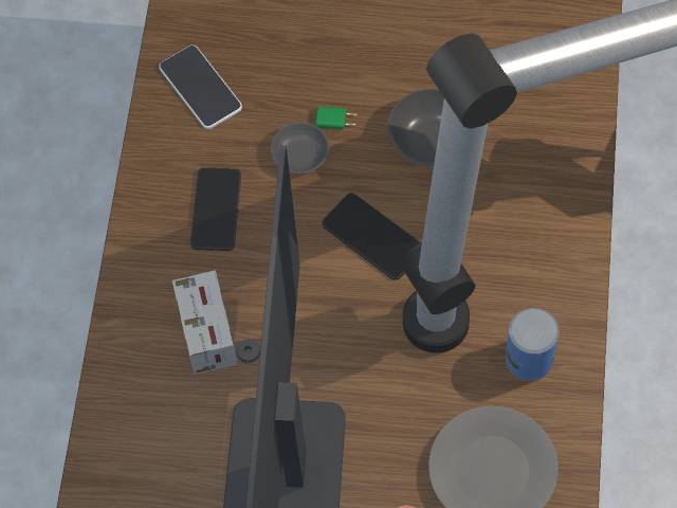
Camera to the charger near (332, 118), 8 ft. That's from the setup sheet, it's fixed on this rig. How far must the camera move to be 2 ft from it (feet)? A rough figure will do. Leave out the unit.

6

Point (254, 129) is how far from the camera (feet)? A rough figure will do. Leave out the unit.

8

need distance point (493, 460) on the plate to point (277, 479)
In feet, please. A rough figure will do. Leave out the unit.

1

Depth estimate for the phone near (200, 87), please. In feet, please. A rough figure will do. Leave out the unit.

8

